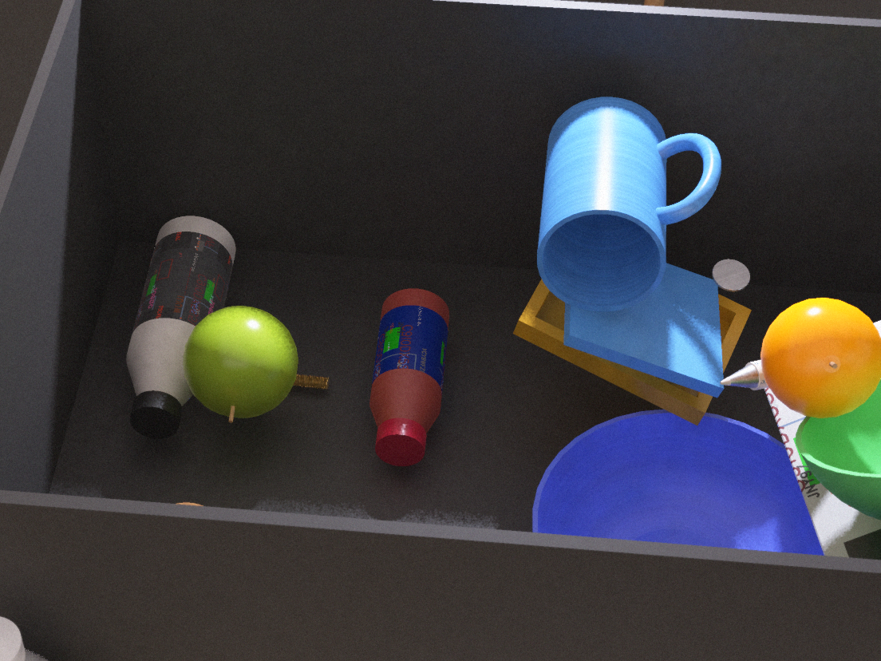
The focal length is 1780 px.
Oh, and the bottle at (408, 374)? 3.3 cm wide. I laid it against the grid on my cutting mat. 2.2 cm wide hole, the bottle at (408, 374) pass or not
no
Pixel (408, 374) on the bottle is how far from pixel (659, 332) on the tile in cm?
12.2 cm
